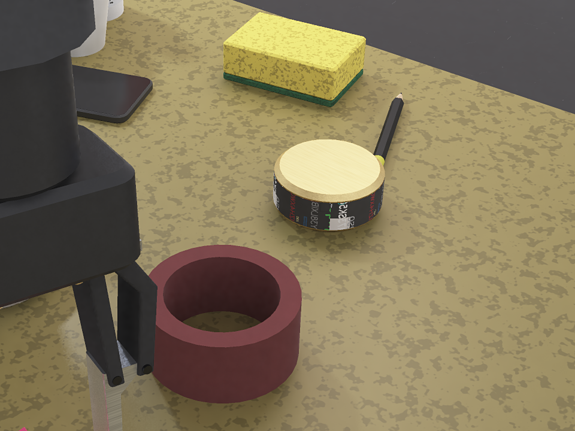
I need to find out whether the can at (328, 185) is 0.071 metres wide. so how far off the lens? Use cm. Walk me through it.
Actual span ≈ 8.3 cm
Edges: (274, 183), (383, 187)
Apparent span = √((383 - 274)² + (187 - 183)²) = 109 px
Focal length ≈ 1150 px
Distance = focal length · actual span / apparent span = 1150 · 8.3 / 109 = 87.6 cm
